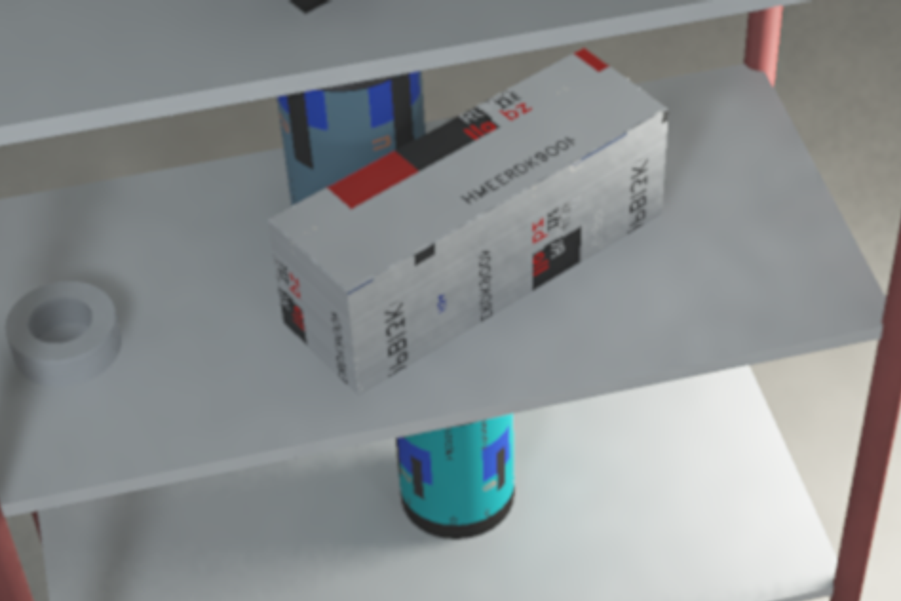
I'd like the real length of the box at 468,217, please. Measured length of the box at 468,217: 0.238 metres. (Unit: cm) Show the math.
Real size: about 23.8 cm (your figure)
No estimate is needed, so the answer is 23.8 cm.
